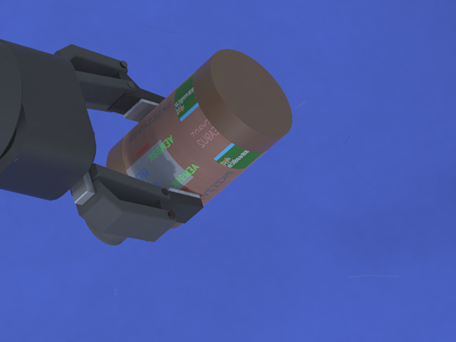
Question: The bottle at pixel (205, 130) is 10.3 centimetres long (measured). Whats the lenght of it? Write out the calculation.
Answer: Real span = 10.3 cm (from the question)
There's nothing to calculate: the length is 10.3 cm.
